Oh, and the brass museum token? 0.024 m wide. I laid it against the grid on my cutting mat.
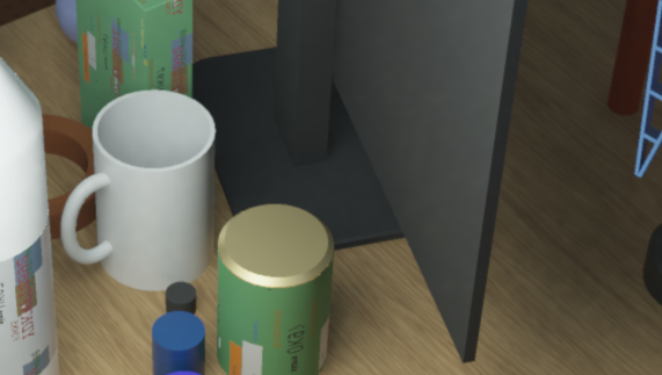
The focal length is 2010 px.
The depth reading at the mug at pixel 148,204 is 1.335 m.
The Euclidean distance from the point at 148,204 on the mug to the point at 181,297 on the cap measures 0.073 m.
